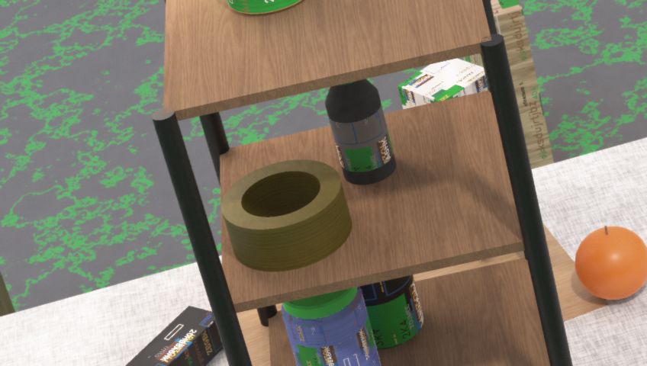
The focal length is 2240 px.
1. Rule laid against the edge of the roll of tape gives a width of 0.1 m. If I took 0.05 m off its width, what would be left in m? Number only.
0.05
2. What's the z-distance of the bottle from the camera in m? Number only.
1.9
